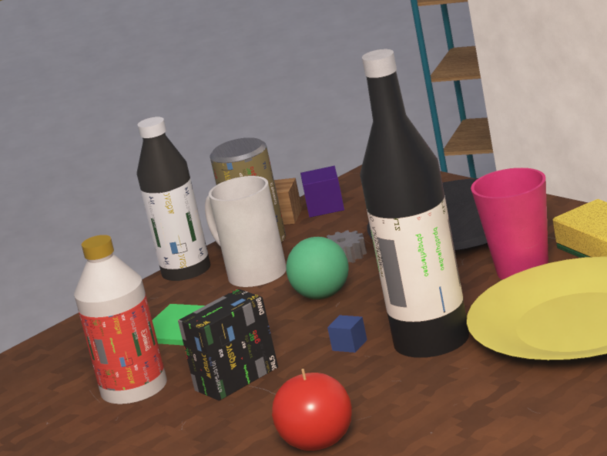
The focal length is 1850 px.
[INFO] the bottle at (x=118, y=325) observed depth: 6 ft
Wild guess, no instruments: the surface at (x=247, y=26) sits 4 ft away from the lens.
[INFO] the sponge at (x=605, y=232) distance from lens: 6 ft
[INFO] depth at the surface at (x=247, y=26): 19 ft
